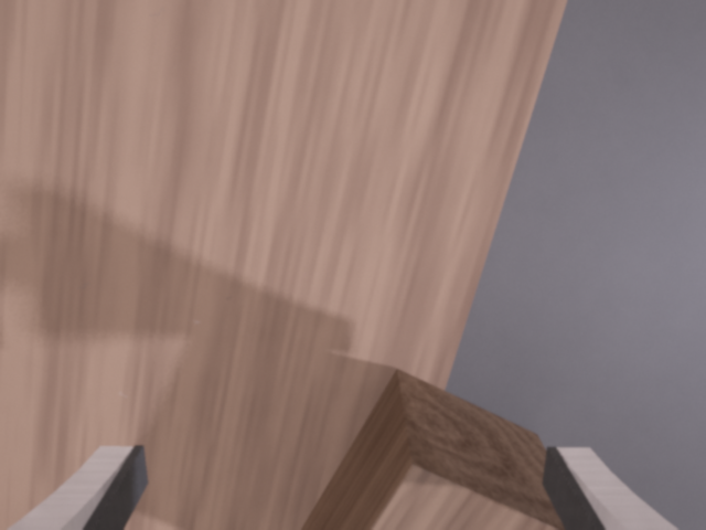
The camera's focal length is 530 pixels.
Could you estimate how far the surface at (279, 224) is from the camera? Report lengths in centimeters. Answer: approx. 13 cm
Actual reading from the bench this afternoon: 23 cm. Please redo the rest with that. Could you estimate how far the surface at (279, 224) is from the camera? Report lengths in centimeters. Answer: 23 cm
